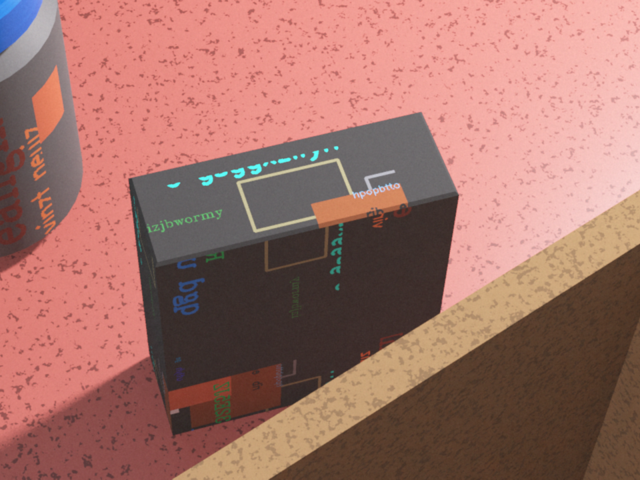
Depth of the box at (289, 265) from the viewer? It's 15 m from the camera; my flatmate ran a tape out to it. I think there's been a mix-up: it looks like 15.4 inches, not 15 m.
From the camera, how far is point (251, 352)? 16.5 inches
